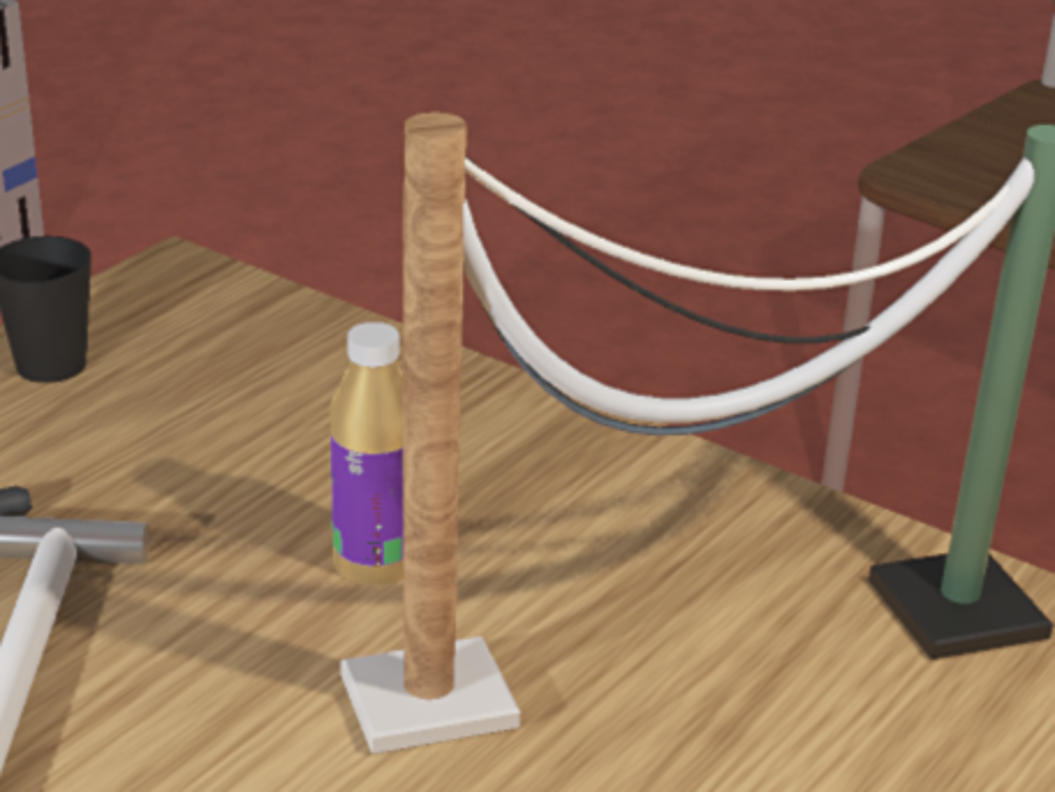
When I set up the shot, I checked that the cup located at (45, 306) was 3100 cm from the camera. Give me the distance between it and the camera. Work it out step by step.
3100 cm can't be right, so I'll go by the picture.
Real span ≈ 6.3 cm
Opposite edges: (1, 310), (89, 310)
Span in the image = 89 − 1 = 88 px
Focal length ≈ 1990 px
Distance = focal length × real span ÷ span in the image = 1990 × 6.3 ÷ 88 = 142.5 cm
